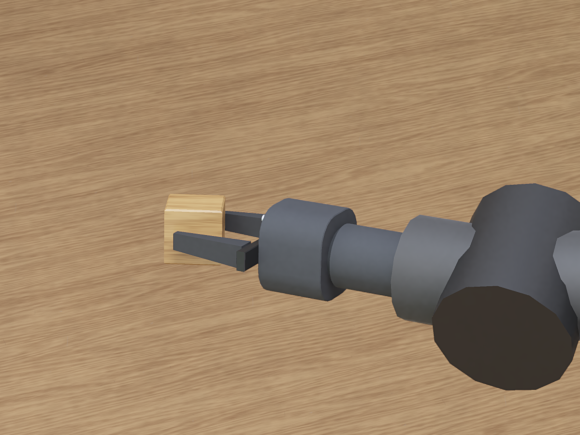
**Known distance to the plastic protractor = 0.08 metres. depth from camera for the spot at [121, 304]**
~2.67 metres

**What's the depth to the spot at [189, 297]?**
~2.69 metres

